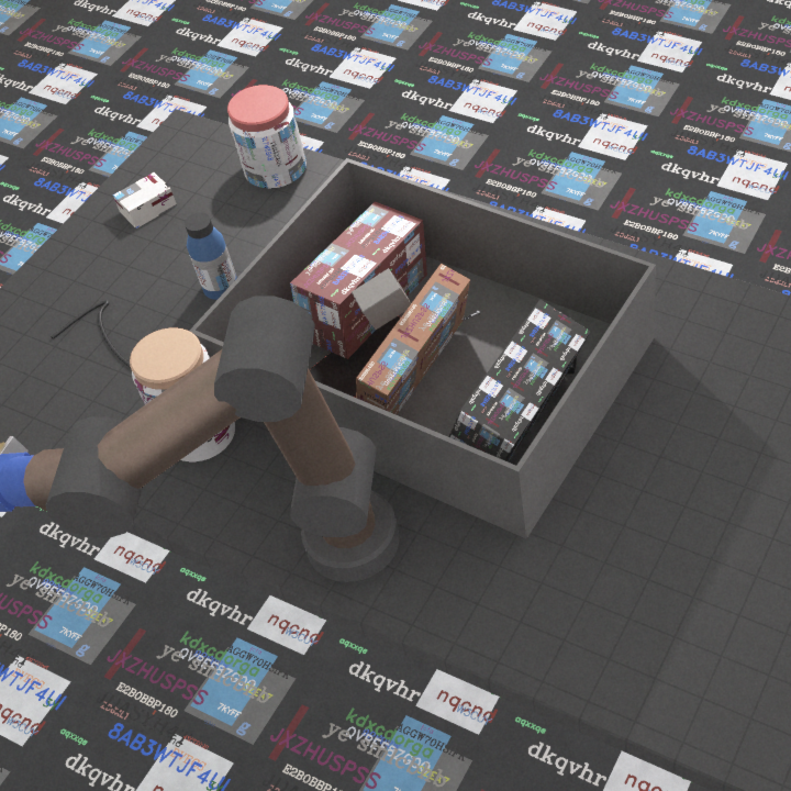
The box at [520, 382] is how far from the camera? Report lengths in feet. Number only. 4.2
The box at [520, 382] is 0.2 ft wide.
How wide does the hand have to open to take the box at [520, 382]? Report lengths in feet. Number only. 0.2
